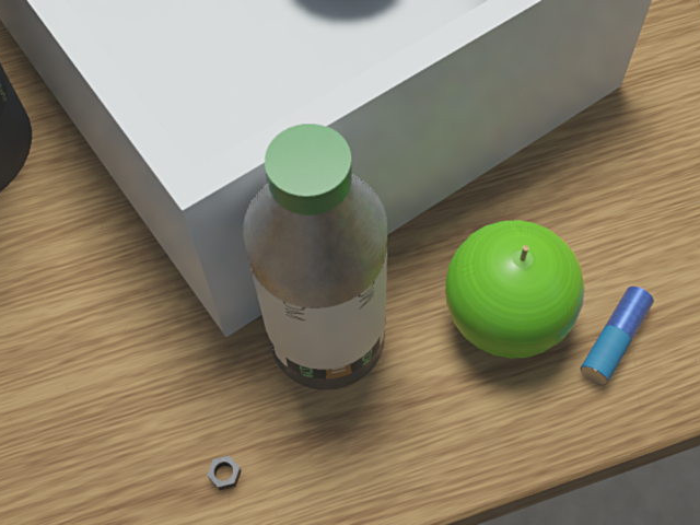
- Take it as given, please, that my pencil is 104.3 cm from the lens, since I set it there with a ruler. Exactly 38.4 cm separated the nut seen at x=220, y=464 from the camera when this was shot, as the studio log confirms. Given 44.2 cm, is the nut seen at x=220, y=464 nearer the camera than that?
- yes
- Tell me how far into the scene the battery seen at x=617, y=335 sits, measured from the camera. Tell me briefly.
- The depth is 39.6 cm.
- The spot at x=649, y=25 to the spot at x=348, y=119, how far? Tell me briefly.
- 22.7 cm
